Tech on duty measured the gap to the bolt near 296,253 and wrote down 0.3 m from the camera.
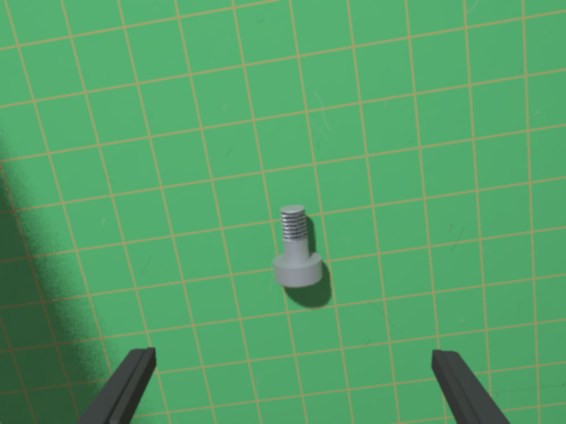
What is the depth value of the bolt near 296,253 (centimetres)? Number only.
30
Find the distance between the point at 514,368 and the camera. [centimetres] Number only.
34
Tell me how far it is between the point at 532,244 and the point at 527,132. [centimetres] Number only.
6.7
